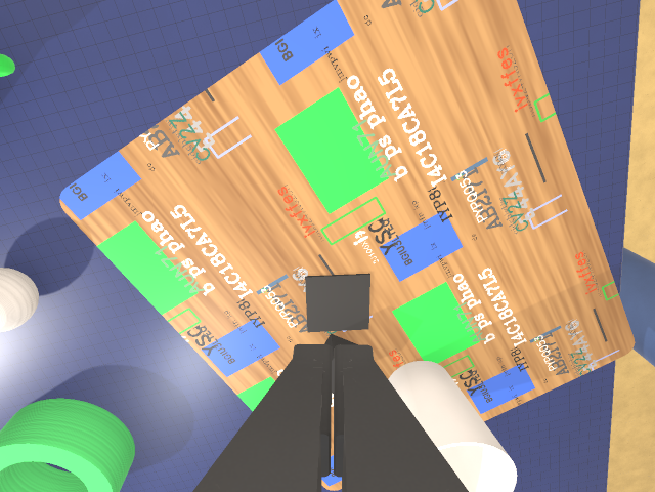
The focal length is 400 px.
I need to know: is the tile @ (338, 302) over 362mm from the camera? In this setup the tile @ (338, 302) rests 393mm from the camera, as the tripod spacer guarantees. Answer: Yes.
